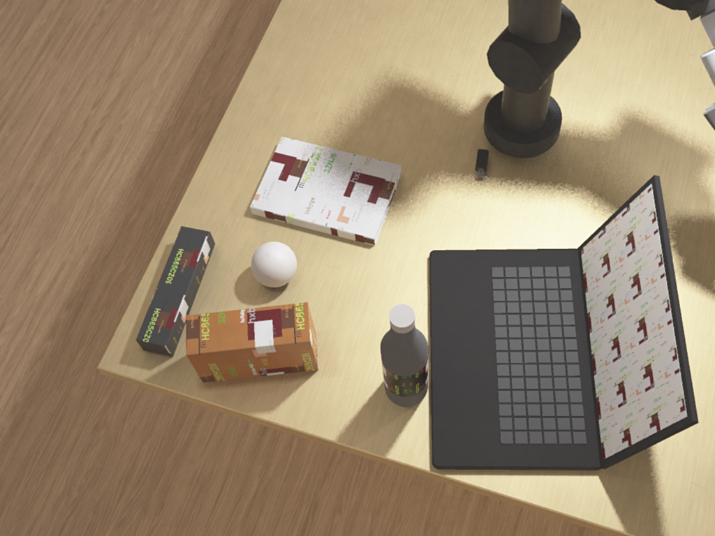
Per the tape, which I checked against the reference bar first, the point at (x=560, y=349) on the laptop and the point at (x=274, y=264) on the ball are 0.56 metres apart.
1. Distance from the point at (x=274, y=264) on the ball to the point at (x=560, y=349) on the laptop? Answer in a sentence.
Between the point at (x=560, y=349) on the laptop and the point at (x=274, y=264) on the ball, the distance is 0.56 metres.
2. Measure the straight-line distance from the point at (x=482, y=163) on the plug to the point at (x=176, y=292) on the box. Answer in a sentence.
The straight-line distance between the point at (x=482, y=163) on the plug and the point at (x=176, y=292) on the box is 0.68 metres.
